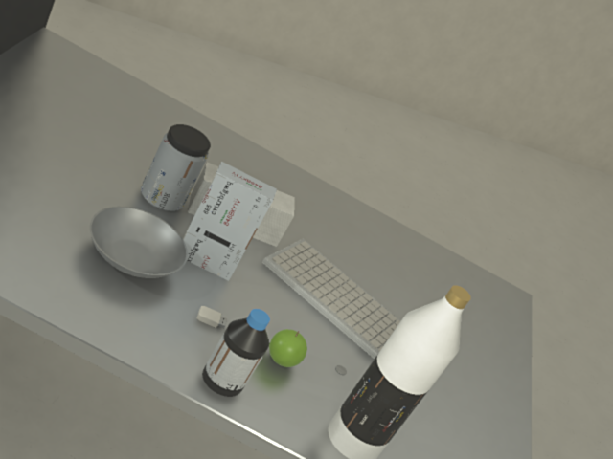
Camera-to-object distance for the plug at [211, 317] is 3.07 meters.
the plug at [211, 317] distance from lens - 3.07 meters
